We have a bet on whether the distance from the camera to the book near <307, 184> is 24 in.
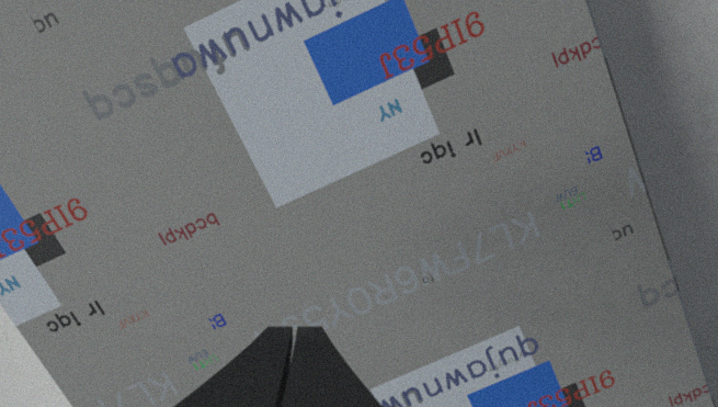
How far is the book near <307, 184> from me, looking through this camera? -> It's 6.1 in away.
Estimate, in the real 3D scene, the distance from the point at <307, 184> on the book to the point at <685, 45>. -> Estimated: 4.3 in.
